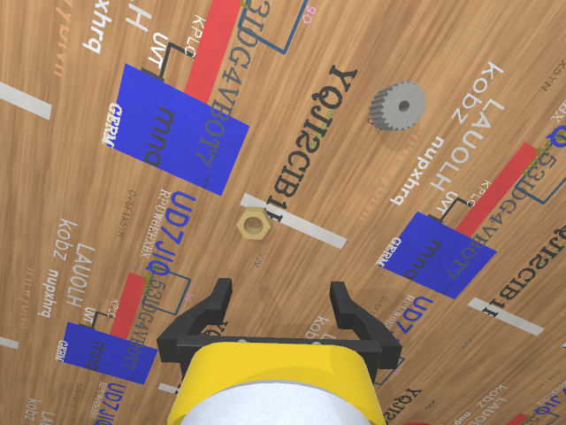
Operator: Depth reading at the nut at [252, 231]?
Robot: 204 mm
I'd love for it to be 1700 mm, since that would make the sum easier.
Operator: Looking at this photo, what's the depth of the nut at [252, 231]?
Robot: 204 mm
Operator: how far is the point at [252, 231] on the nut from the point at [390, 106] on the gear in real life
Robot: 144 mm
